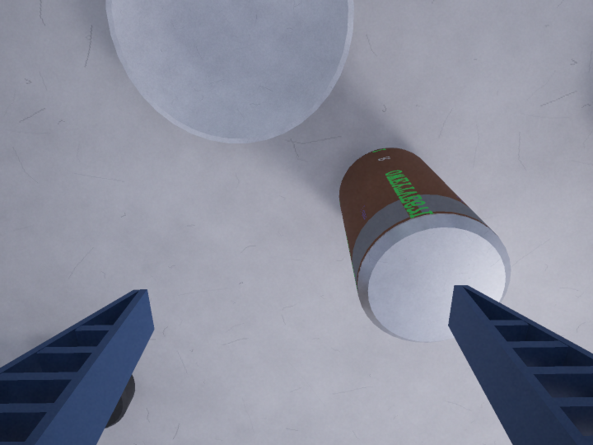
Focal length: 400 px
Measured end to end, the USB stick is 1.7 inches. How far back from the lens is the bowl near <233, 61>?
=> 9.6 inches
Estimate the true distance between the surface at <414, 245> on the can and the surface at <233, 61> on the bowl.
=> 6.4 inches
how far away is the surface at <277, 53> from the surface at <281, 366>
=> 10 inches
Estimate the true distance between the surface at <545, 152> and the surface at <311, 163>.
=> 6.2 inches
